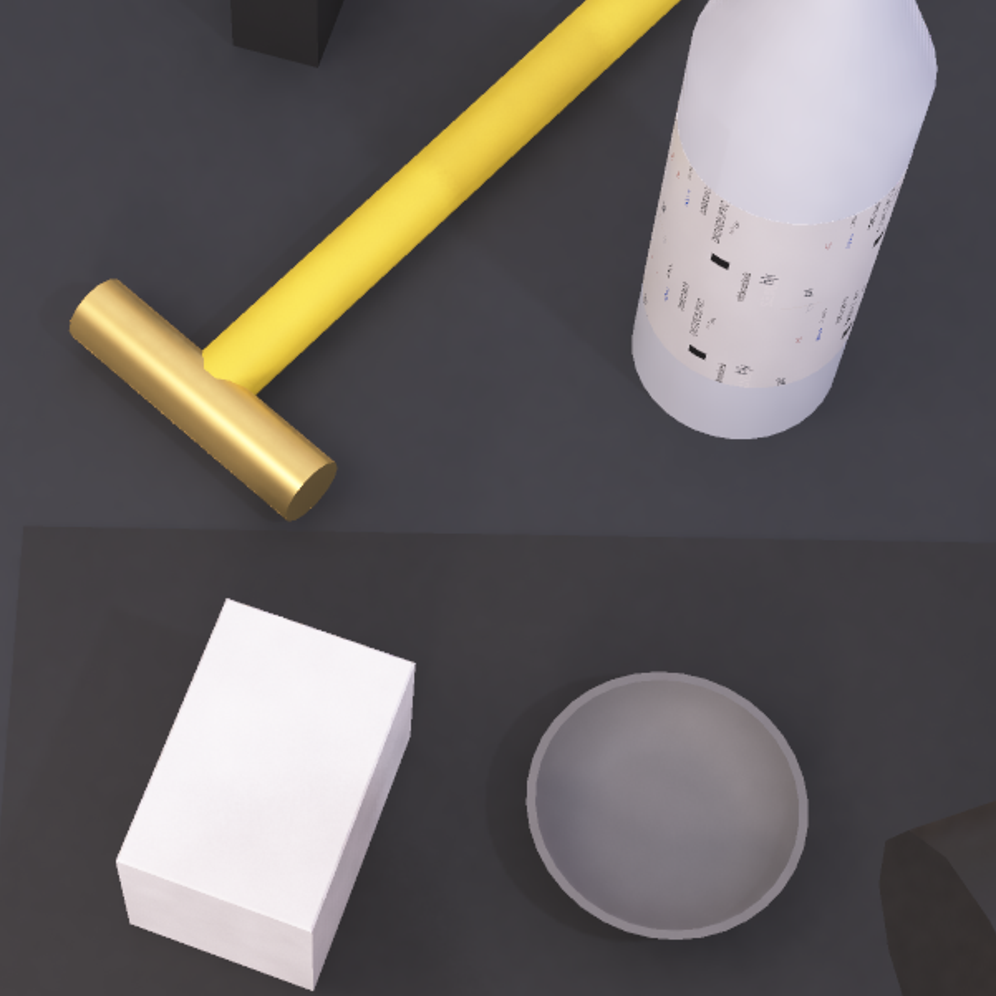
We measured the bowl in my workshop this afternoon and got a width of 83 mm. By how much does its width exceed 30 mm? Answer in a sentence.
Going by the figure you gave, it's 53 mm.
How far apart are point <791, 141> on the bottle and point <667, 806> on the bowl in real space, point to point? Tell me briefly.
213 mm
